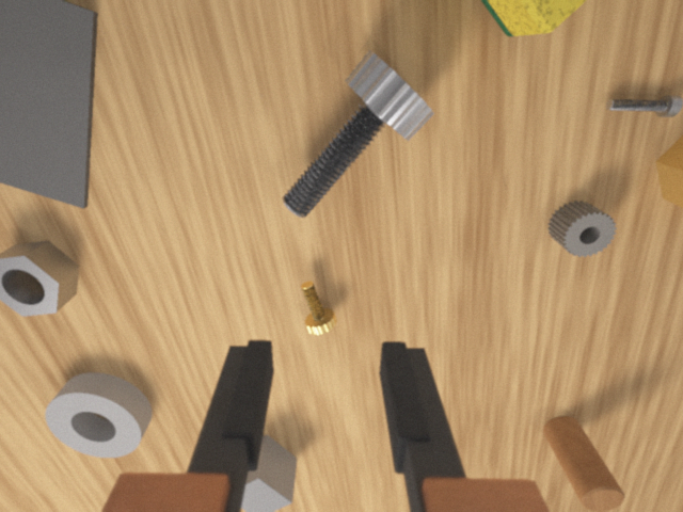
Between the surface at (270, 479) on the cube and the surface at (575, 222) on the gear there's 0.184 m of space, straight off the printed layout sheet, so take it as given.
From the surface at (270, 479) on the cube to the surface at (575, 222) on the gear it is 0.184 m.
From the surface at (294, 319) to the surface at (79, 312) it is 0.102 m.
